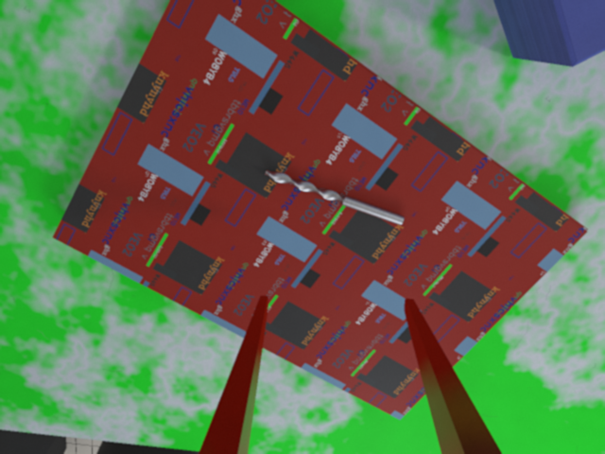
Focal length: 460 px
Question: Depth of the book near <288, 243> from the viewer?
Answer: 21.7 centimetres

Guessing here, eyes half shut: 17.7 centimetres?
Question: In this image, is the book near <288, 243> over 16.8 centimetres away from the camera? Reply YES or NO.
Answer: YES

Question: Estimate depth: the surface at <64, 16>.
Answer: 18.8 centimetres

